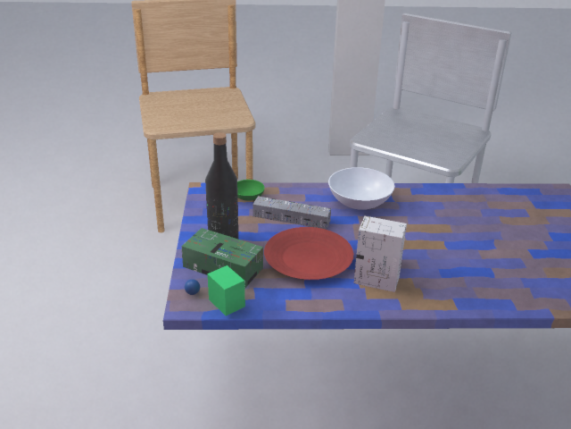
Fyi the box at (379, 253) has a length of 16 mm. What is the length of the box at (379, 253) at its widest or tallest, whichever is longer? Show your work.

16 mm can't be right, so I'll go by the picture.
Distance from the camera ≈ 150.6 cm
Opposite edges: (374, 287), (383, 220)
Apparent size = √((383 − 374)² + (287 − 220)²) = 68 px
Focal length ≈ 660 px
True size = distance from the camera × apparent size / focal length = 150.6 × 68 / 660 = 15.5 cm
